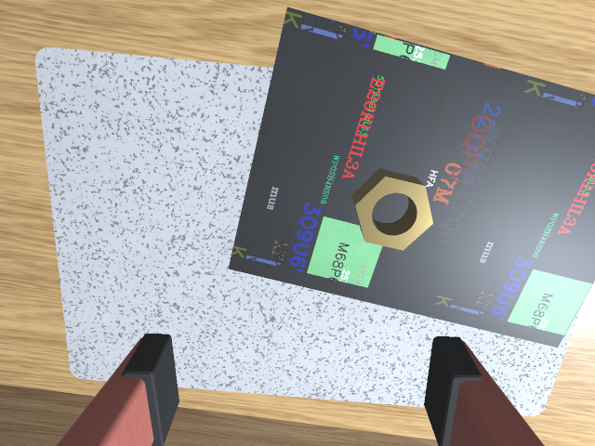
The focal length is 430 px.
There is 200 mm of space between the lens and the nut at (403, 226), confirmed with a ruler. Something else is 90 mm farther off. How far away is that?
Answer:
That comes to 290 mm.
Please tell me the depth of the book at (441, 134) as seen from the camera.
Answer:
The depth is 195 mm.
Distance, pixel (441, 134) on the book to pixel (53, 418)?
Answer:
1408 mm
